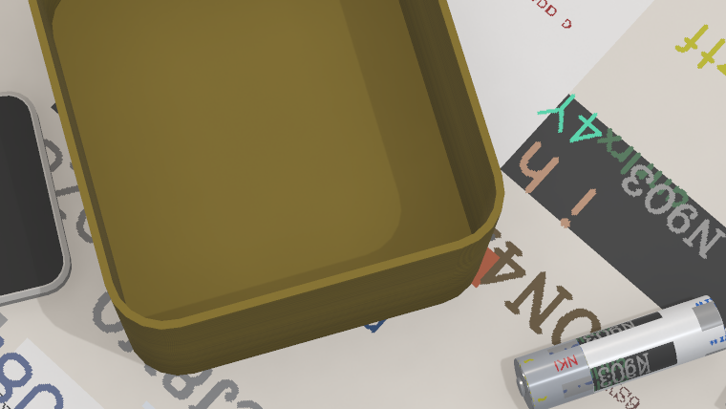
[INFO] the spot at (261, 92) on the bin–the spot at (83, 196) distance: 10.9 cm
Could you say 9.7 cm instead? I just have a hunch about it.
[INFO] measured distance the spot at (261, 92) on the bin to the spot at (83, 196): 10.9 cm
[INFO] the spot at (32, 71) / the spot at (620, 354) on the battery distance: 21.3 cm
